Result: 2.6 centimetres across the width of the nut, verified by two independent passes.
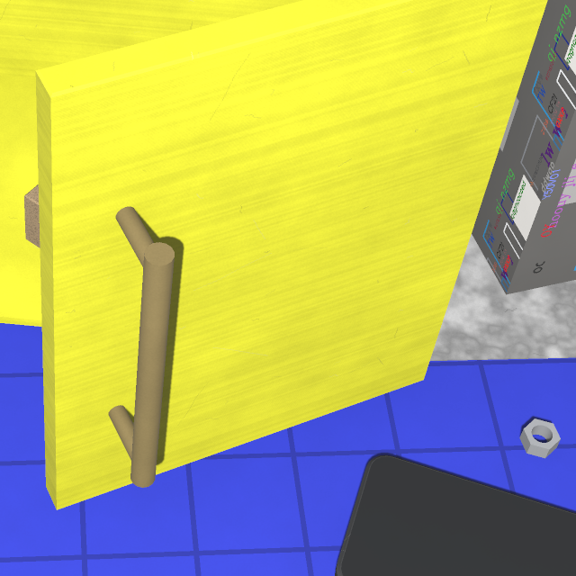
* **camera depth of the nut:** 95.8 centimetres
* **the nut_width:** 2.6 centimetres
